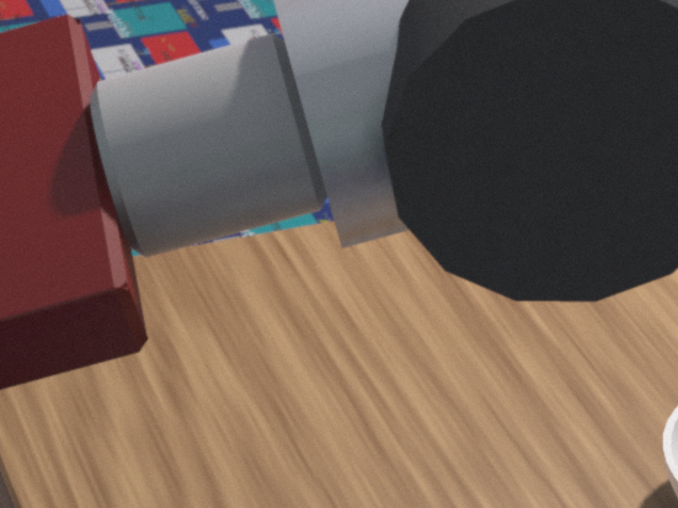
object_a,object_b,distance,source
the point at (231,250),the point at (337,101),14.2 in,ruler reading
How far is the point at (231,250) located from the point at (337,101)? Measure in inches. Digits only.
14.2
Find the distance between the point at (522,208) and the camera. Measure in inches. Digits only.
19
